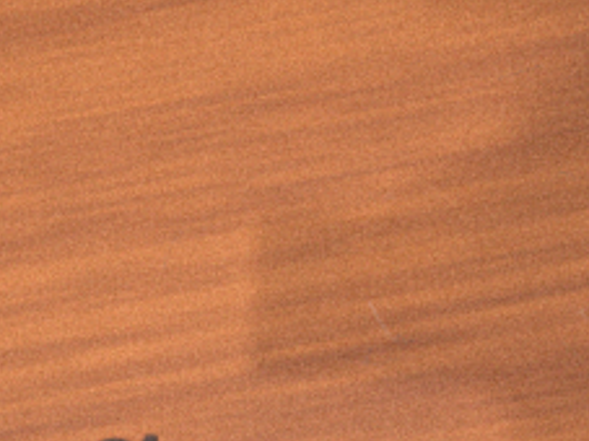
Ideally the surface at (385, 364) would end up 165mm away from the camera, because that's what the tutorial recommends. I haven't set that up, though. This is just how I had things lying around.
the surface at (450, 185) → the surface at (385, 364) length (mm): 41
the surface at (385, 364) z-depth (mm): 185
